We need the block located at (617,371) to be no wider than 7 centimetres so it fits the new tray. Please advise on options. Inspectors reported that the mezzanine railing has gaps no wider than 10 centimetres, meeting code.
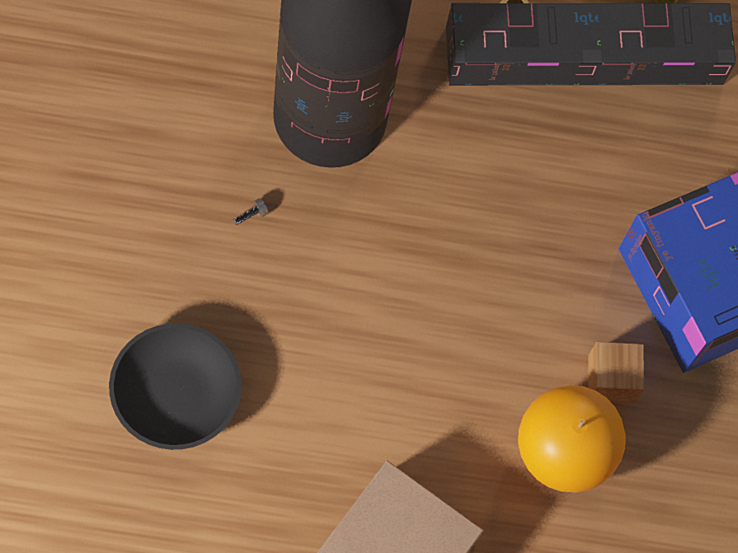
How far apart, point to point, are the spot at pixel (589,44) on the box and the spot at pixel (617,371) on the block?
22 centimetres
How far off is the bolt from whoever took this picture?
136 centimetres
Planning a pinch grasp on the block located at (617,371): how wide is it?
3 centimetres
